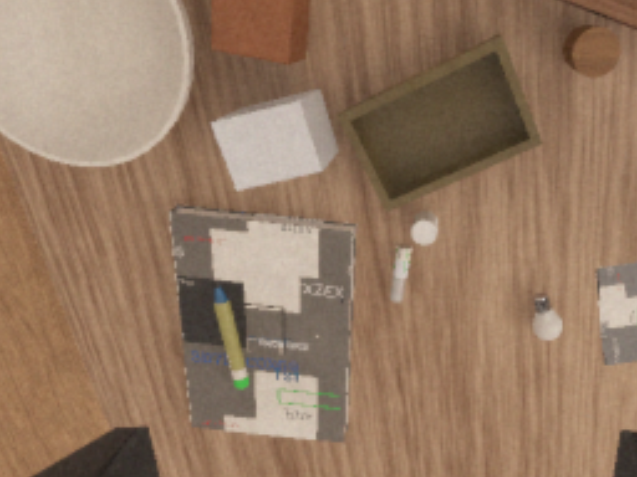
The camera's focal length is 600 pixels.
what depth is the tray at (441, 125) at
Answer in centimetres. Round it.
40 centimeters
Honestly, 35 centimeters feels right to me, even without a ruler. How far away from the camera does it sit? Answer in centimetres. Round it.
40 centimeters
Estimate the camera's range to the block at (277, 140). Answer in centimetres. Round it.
37 centimeters
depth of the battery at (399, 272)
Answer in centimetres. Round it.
44 centimeters
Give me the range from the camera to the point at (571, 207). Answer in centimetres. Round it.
40 centimeters
